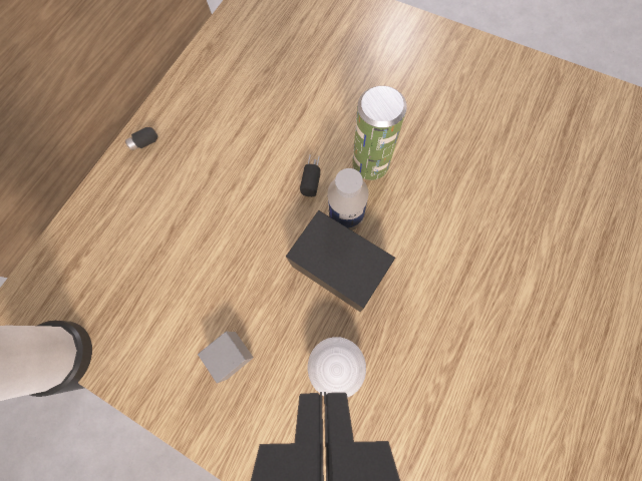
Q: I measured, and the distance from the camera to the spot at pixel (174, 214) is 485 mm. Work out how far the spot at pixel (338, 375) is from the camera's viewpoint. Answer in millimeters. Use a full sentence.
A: The spot at pixel (338, 375) has a depth from the camera of 353 mm.
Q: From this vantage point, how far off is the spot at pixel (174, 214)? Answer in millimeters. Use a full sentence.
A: The spot at pixel (174, 214) has a depth from the camera of 485 mm.
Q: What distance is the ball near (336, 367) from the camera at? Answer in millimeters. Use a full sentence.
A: The z-distance from the camera to the ball near (336, 367) is 355 mm.
